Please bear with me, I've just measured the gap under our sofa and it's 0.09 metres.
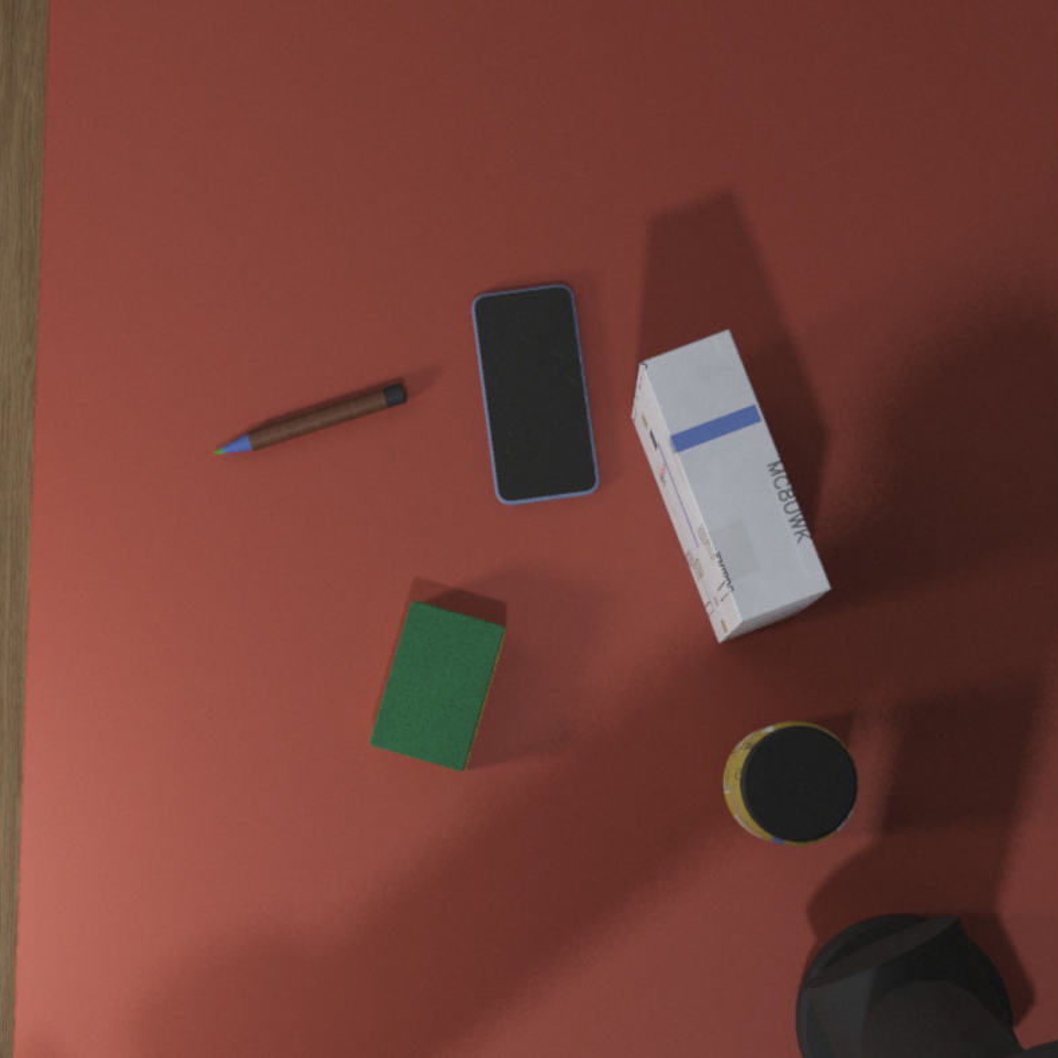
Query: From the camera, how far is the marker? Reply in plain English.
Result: The range from the camera to the marker is 1.46 metres.
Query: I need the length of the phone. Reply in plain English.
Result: Along its longest axis, the phone measures 0.15 metres.
